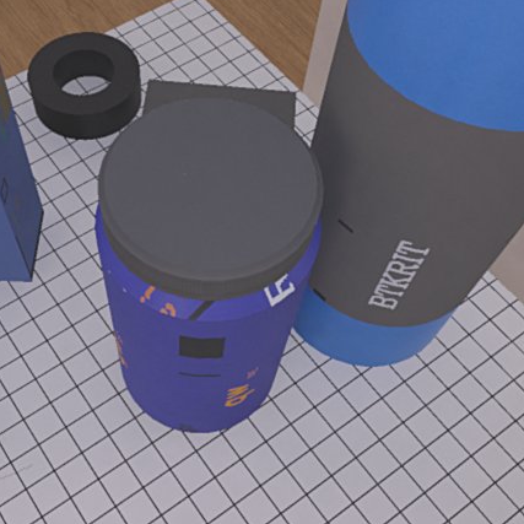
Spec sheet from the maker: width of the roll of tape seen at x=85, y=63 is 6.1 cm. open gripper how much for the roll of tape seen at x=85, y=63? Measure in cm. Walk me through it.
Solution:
Actual span ≈ 6.1 cm (from the question)
There's nothing to calculate: the width is 6.1 cm.
